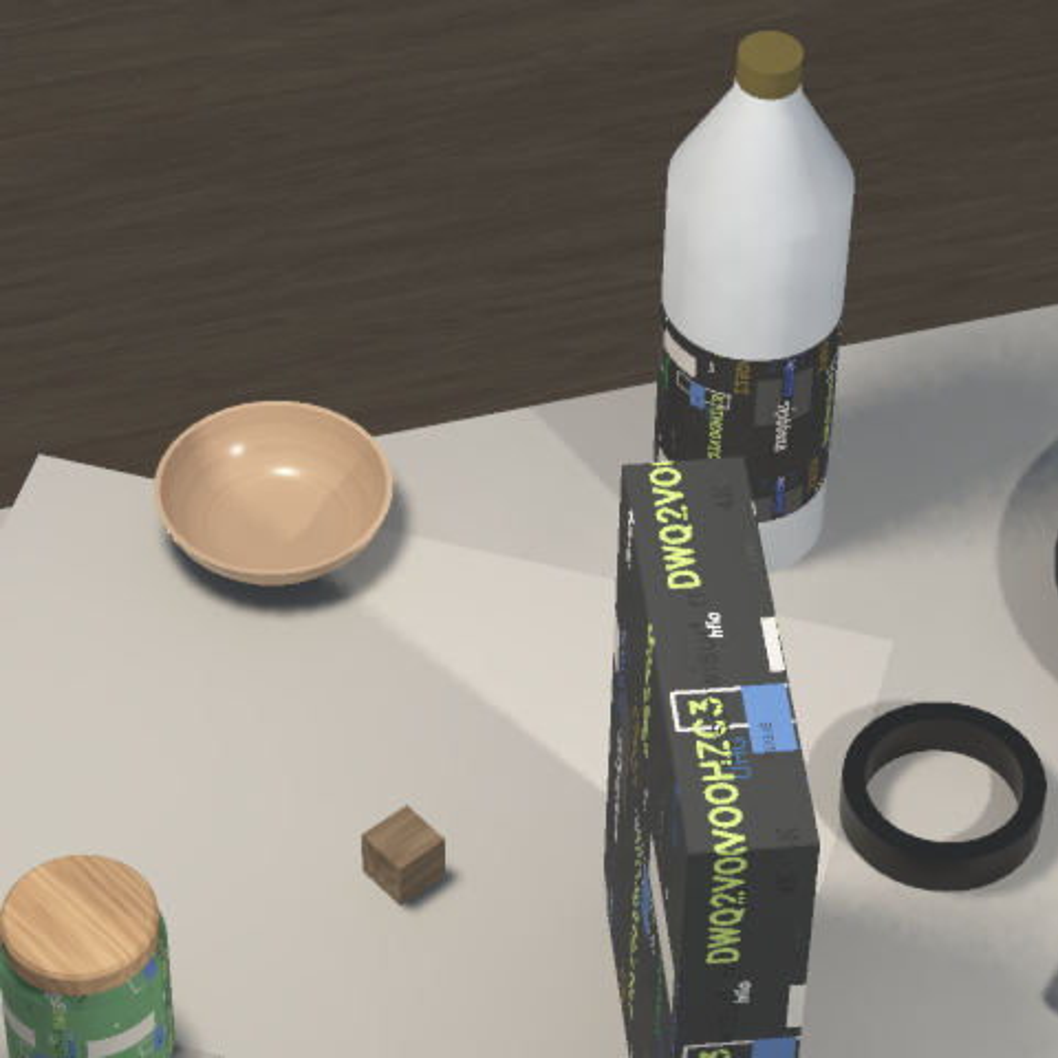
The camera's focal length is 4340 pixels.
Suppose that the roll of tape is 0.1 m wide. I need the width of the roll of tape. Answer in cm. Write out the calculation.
Real size ≈ 10.0 cm (given)
So the width is 10.0 cm.
